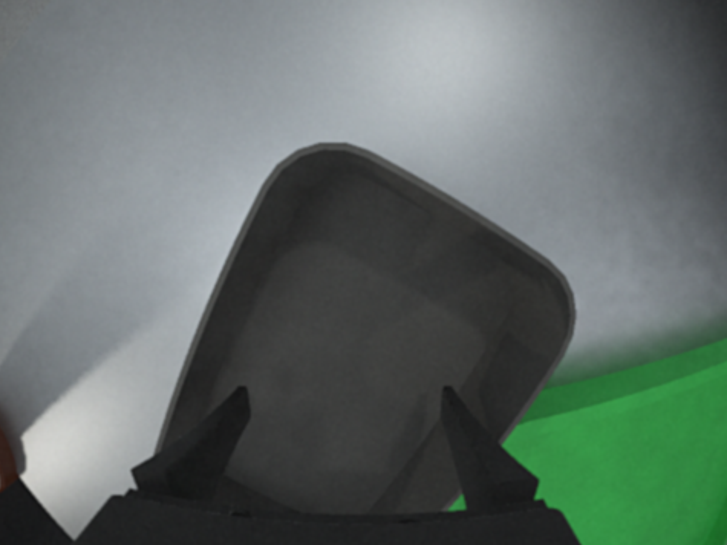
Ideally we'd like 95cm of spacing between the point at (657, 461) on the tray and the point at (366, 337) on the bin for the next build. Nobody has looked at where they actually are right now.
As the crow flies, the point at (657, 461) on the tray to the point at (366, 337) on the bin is 20cm.
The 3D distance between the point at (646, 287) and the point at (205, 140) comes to 22cm.
